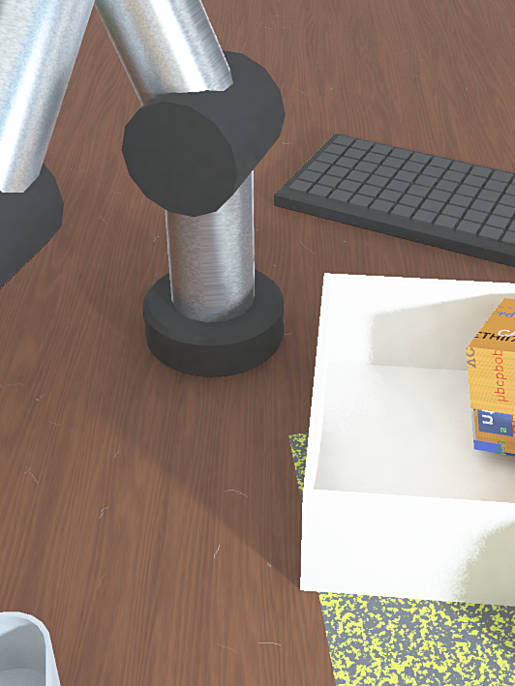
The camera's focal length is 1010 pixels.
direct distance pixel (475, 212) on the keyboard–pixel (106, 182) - 33.1 cm
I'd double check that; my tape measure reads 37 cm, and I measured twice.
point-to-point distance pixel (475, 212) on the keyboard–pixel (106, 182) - 37 cm
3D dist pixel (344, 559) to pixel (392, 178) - 49.7 cm
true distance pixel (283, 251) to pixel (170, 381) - 20.4 cm
